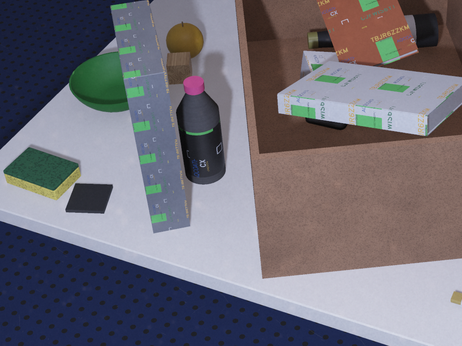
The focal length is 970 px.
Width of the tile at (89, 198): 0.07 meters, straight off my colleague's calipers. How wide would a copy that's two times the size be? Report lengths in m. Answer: 0.14 meters.
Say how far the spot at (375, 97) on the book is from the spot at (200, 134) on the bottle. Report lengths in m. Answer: Approximately 0.33 meters.
